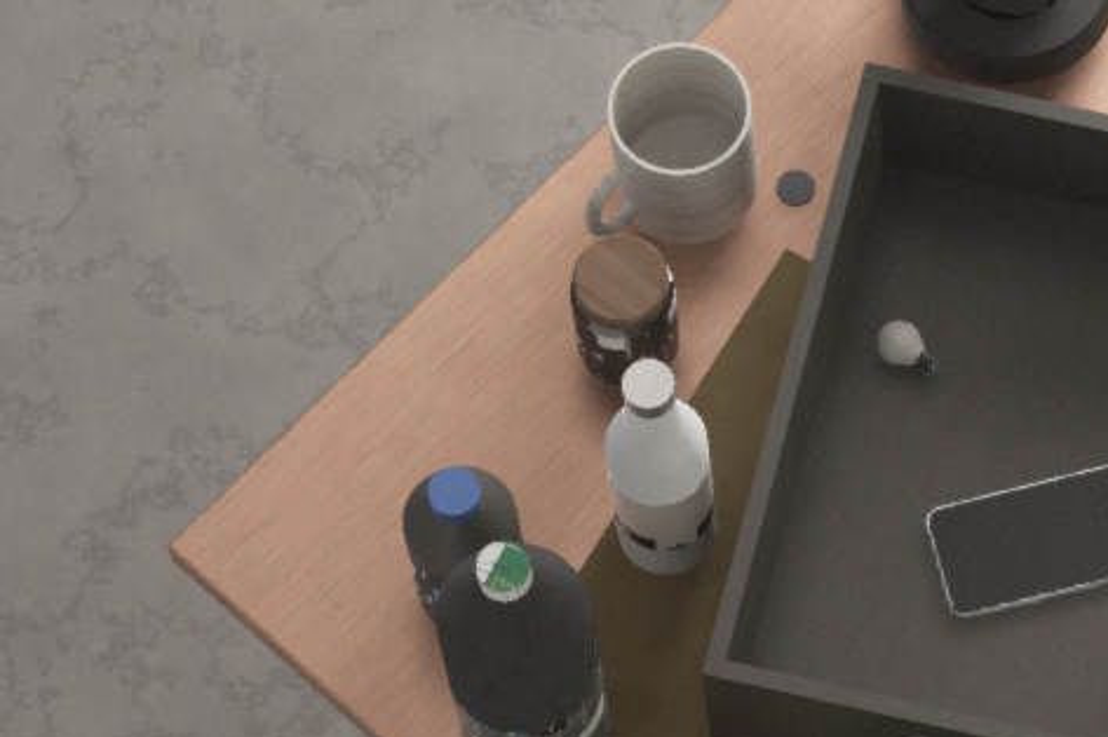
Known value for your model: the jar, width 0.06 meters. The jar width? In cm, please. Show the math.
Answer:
Physical span = 6.0 cm (from the question)
There's nothing to calculate: the width is 6.0 cm.
